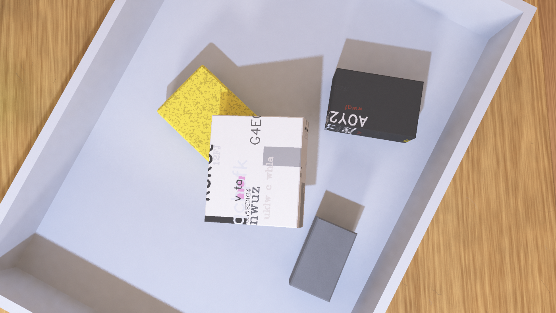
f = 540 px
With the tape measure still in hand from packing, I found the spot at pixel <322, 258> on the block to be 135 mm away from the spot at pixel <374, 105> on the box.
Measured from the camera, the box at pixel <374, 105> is 454 mm away.
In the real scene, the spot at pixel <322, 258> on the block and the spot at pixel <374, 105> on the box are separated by 135 mm, point to point.
